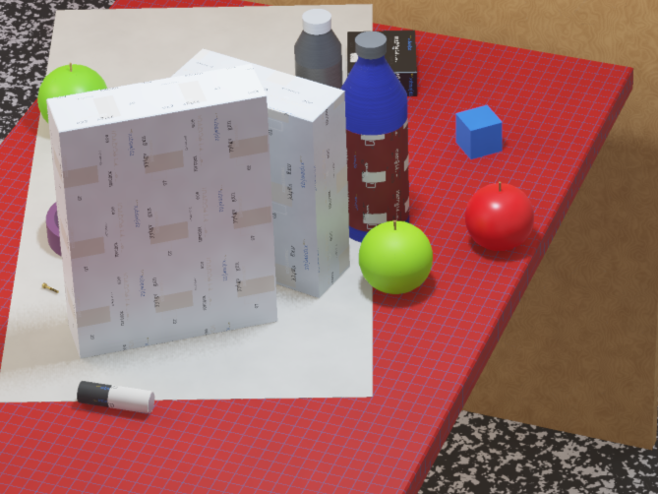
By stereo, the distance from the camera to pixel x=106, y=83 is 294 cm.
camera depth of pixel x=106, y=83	294 cm
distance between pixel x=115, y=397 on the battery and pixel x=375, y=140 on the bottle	32 cm
